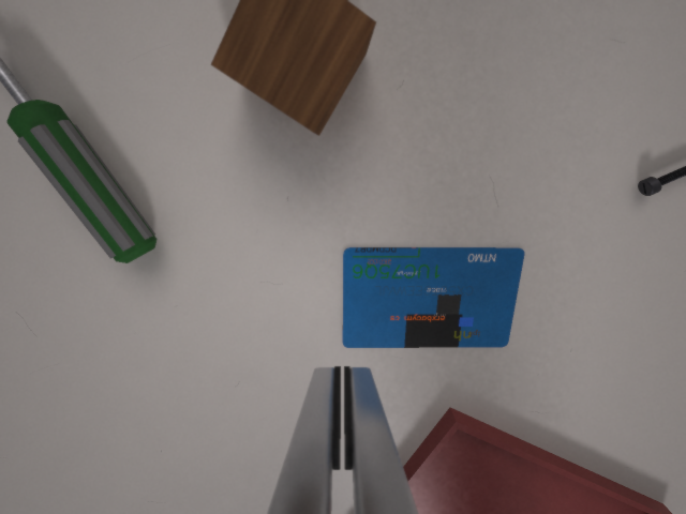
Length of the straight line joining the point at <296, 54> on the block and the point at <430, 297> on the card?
Approx. 118 millimetres
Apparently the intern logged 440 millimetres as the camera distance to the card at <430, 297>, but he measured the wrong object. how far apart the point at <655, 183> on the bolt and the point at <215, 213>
Approx. 191 millimetres
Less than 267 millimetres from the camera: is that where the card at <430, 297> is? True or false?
True
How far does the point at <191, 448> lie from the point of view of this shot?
Approx. 194 millimetres
